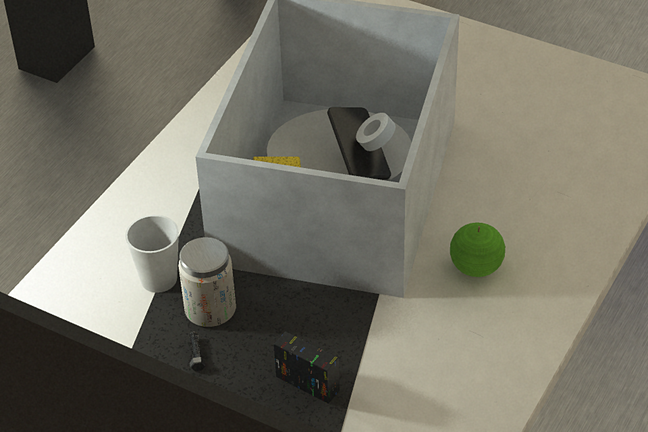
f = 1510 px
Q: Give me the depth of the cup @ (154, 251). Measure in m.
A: 2.15
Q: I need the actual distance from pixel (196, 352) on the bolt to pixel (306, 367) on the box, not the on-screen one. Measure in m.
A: 0.18
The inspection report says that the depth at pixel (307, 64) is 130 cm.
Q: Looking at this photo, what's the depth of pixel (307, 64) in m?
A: 1.3
